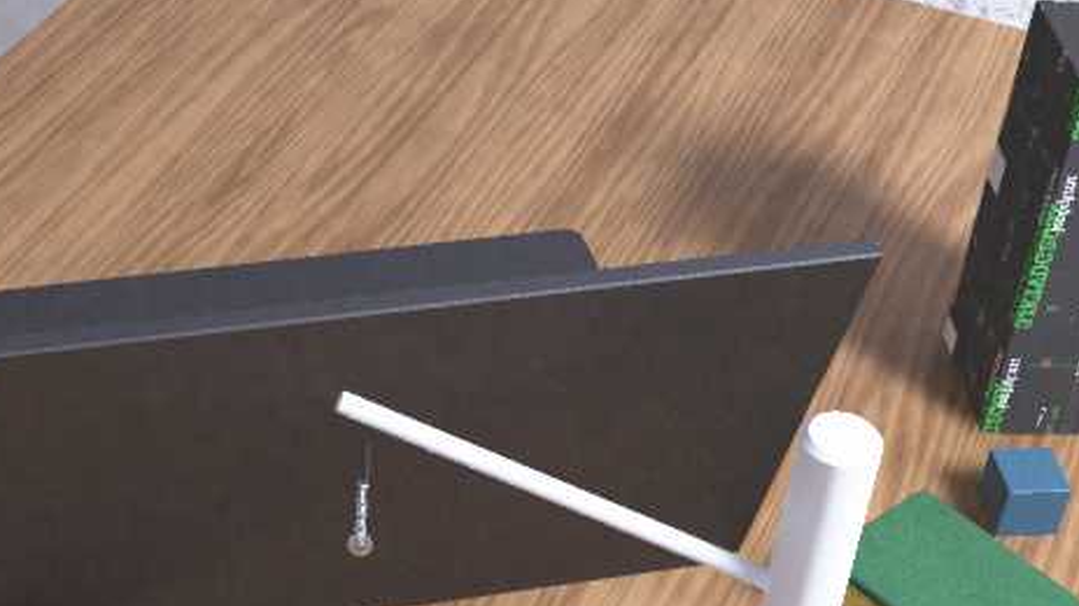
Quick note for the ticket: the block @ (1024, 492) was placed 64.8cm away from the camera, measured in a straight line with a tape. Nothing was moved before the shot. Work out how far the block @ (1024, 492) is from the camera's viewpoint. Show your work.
Distance = 64.8 cm, as given
Answer: 64.8 cm
